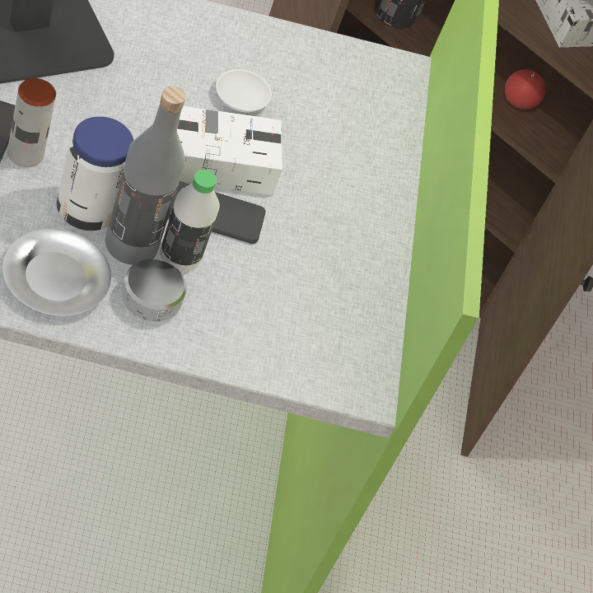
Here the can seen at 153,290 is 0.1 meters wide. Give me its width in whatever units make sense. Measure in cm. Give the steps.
Actual span ≈ 10.0 cm (your figure)
Answer: 10.0 cm
